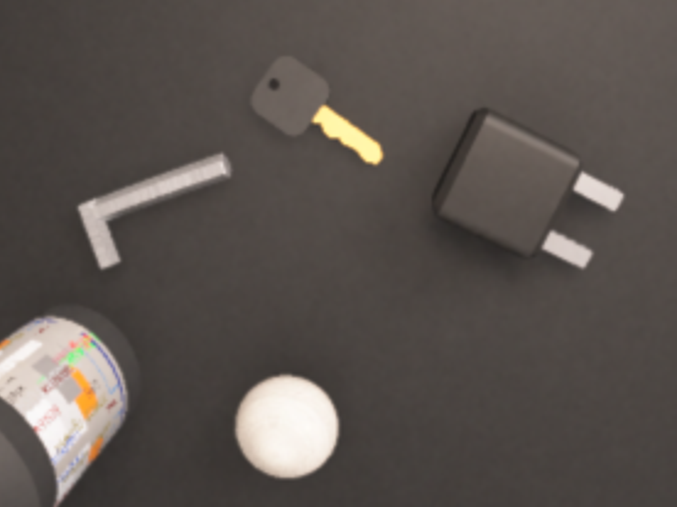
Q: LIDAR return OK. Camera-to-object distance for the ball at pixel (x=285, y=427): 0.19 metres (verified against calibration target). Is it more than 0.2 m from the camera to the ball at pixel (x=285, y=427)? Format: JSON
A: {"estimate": false}
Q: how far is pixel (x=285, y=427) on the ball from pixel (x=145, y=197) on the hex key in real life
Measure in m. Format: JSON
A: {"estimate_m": 0.083}
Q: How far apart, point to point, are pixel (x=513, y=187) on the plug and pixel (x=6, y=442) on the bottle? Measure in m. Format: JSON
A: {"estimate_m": 0.151}
